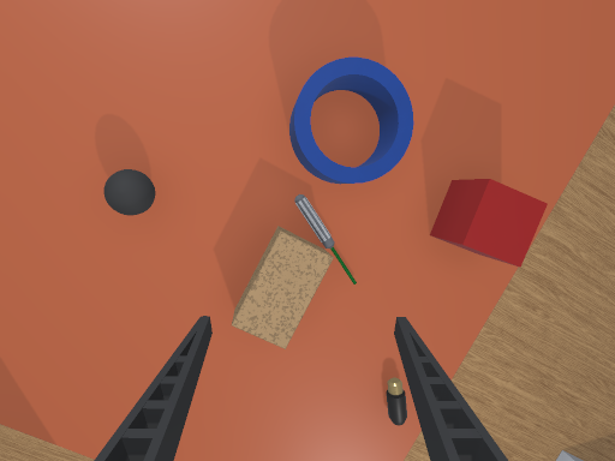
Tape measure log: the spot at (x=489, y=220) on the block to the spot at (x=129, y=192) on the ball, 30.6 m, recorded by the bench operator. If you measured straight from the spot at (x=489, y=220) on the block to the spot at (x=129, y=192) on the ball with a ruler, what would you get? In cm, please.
It looks closer to 30.6 centimetres, so I'd double-check that 30.6 m.
